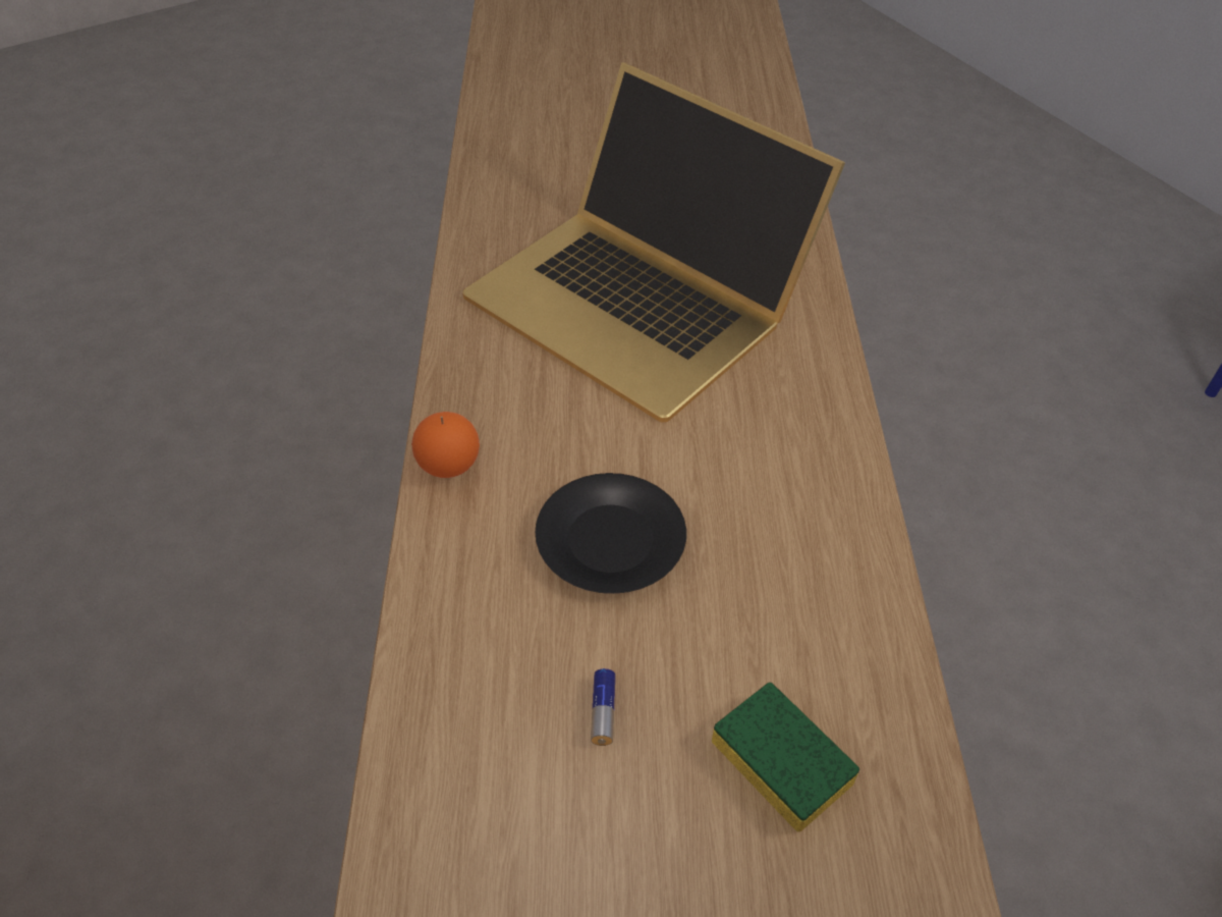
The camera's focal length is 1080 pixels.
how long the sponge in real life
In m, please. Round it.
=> 0.12 m or so.
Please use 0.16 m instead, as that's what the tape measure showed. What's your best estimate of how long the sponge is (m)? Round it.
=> 0.16 m.
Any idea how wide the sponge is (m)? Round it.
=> 0.11 m wide.
